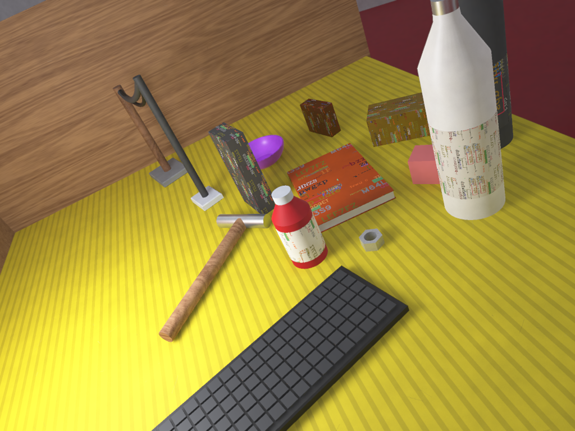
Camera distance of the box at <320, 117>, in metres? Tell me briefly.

The box at <320, 117> is at a depth of 1.005 meters.

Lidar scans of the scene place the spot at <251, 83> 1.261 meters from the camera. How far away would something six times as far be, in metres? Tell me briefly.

It works out to 7.566 meters.

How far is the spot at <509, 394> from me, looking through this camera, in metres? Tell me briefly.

The camera is separated from the spot at <509, 394> by 0.465 meters.

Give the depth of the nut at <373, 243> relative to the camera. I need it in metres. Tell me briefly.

The range from the camera to the nut at <373, 243> is 0.685 meters.

